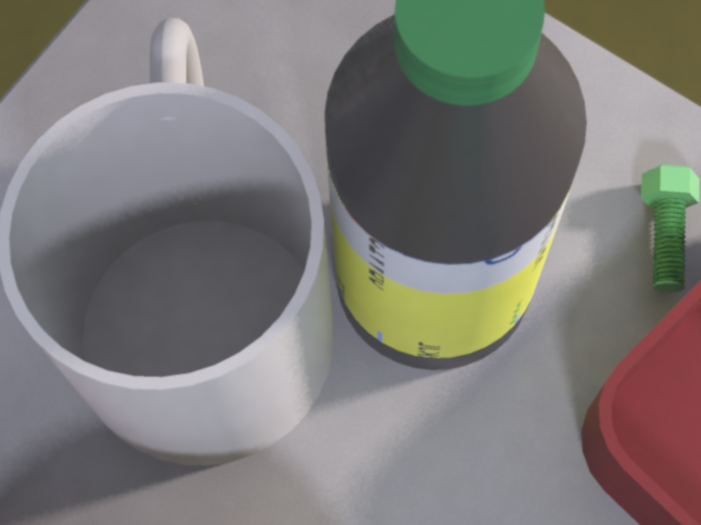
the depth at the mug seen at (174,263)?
approximately 44 centimetres
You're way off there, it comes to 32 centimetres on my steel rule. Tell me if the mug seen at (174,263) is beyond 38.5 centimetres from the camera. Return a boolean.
false
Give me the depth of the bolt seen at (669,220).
approximately 31.6 centimetres
